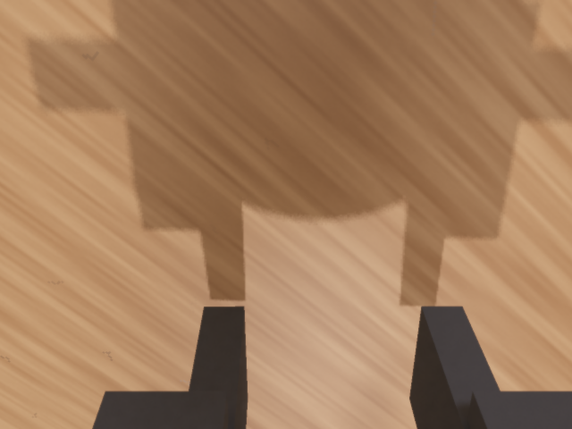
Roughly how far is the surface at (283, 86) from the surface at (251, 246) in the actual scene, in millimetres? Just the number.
35

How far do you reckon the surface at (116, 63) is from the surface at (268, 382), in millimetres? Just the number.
81

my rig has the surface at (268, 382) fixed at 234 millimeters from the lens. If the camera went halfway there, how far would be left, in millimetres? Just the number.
117

